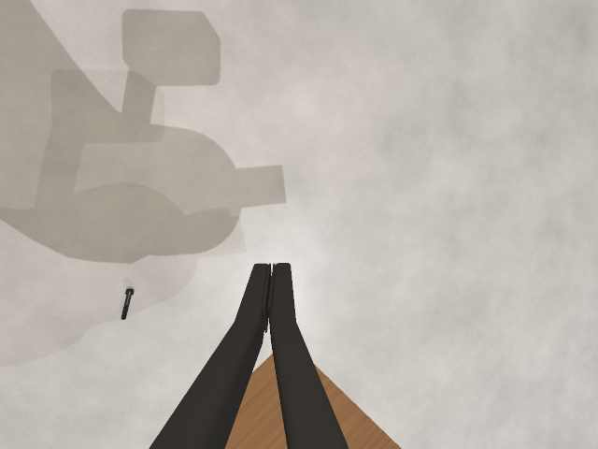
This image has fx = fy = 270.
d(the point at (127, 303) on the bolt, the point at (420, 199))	0.222 meters
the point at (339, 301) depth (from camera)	0.21 meters
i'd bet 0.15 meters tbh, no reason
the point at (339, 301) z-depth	0.21 meters
